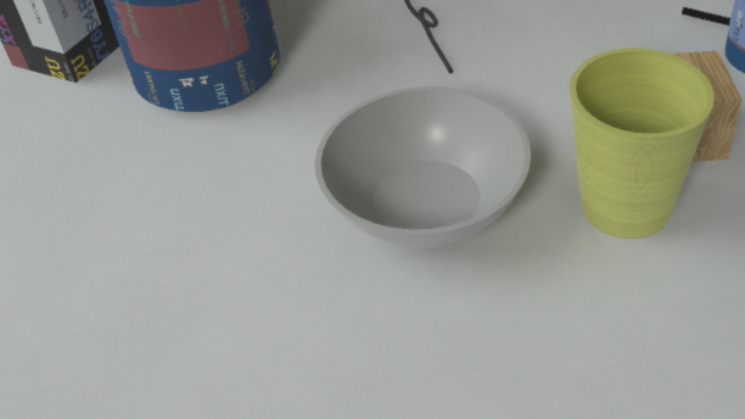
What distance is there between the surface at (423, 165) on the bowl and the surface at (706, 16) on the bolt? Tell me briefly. Roughly 8.9 in in a straight line.
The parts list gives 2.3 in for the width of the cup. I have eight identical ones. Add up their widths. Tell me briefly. That would be 18.4 in.
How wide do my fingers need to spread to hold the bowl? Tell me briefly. 4.1 in
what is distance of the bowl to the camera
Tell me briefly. That's 18.9 in.
